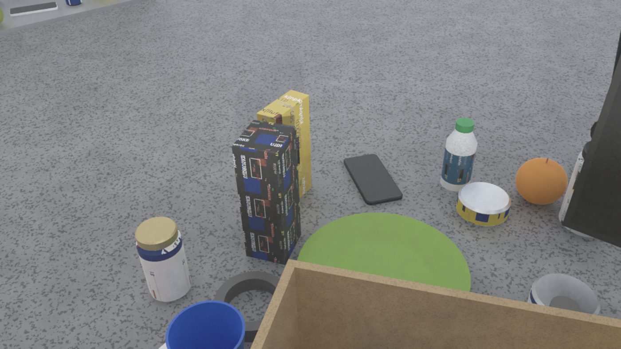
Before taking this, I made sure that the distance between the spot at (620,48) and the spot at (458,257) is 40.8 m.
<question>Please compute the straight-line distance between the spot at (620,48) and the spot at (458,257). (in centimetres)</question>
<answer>It looks closer to 40.8 centimetres, so I'd double-check that 40.8 m.</answer>
